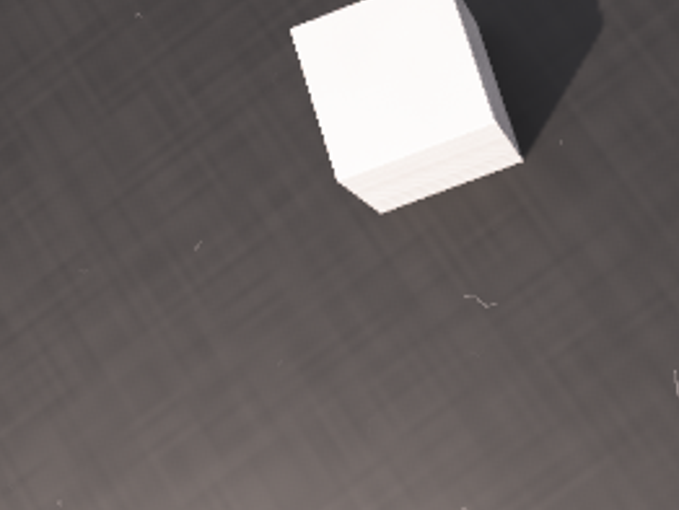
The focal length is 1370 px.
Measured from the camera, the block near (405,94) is 35.9 centimetres away.
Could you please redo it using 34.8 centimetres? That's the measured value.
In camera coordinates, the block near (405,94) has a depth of 34.8 centimetres.
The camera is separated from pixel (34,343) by 41.4 centimetres.
